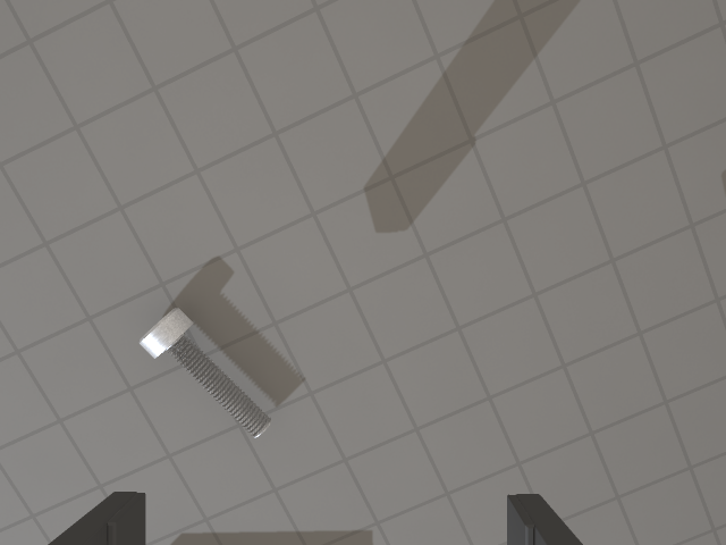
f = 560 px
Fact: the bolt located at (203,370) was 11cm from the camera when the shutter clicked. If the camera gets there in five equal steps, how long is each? 2.2cm
